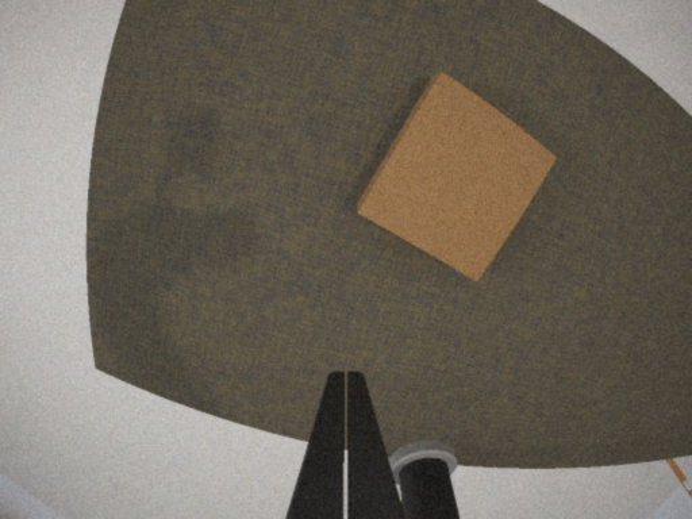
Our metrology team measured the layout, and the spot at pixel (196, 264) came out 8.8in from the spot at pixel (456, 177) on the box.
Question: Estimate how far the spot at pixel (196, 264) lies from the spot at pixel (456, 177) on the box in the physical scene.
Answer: 8.8in.

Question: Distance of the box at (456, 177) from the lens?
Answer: 9.1in.

